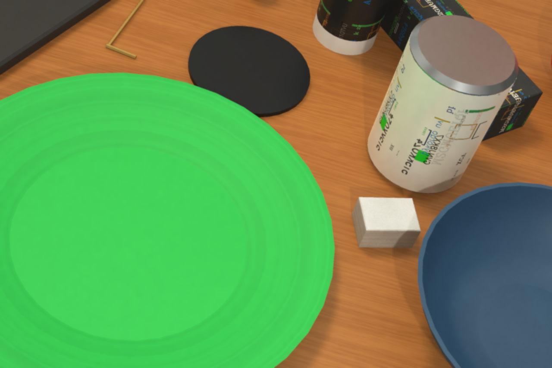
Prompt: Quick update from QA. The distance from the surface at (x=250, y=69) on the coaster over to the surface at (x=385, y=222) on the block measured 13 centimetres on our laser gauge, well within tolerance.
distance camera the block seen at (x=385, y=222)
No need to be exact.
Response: Approx. 46 centimetres.

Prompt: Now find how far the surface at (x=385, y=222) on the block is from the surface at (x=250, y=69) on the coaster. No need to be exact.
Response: 13 centimetres.

